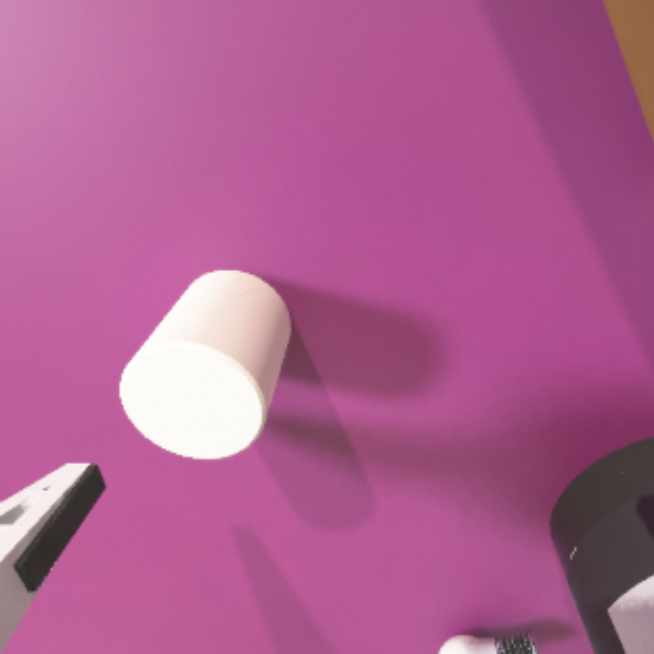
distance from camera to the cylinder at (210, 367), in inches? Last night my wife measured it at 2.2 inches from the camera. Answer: 2.2 inches
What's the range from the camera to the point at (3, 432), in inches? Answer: 3.7 inches
